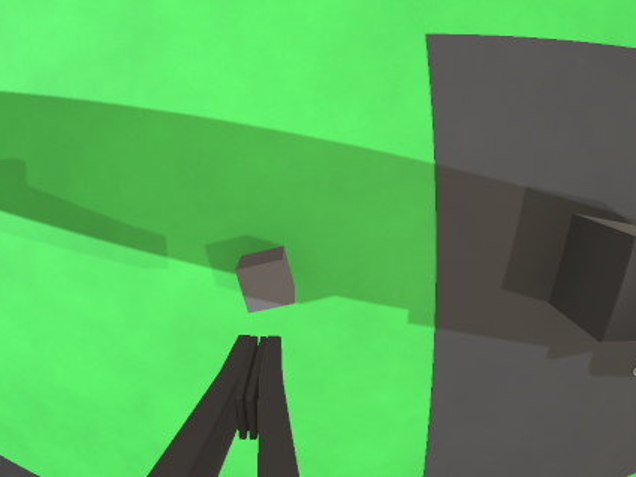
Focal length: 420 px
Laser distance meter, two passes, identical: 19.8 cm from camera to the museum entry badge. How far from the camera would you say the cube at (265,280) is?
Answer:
About 18.9 cm
